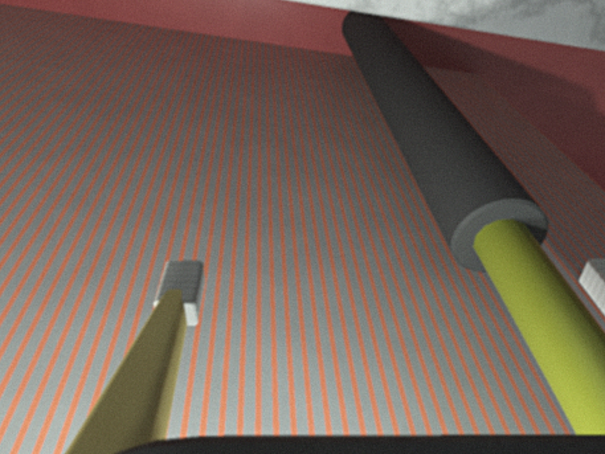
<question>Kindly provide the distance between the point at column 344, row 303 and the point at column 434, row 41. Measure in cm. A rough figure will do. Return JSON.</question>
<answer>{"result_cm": 82}</answer>
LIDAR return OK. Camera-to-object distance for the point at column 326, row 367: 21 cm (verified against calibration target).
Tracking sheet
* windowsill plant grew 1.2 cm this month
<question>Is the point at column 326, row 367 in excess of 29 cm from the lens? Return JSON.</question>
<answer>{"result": false}</answer>
